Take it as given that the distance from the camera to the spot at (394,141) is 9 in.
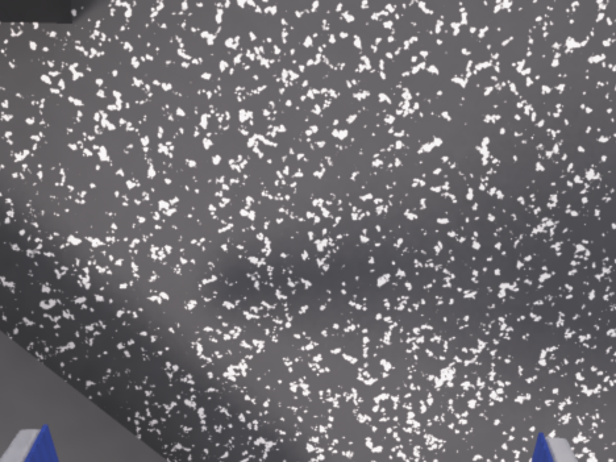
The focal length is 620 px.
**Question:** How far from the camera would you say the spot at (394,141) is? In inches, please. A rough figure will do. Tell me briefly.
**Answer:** Depth: 9 in.

